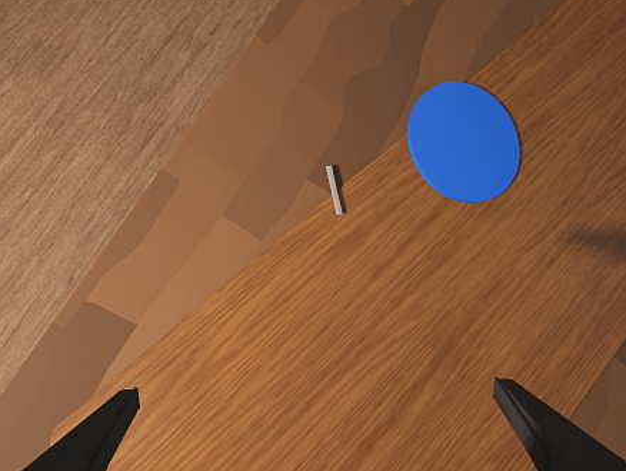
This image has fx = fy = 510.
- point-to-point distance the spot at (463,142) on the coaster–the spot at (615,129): 16.4 cm
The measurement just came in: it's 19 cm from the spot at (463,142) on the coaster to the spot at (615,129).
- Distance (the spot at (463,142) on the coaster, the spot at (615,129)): 19 cm
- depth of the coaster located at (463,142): 45.8 cm
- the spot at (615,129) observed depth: 52.4 cm
